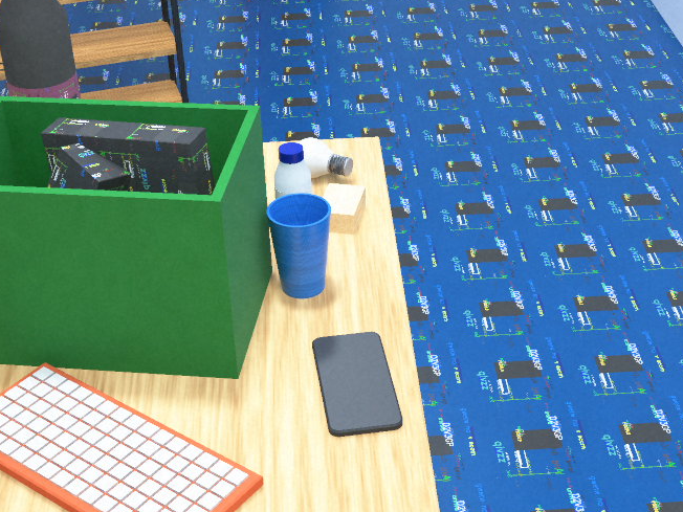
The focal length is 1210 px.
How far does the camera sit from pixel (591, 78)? roughly 321.5 cm
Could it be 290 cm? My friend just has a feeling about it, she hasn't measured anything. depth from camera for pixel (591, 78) roughly 321.5 cm
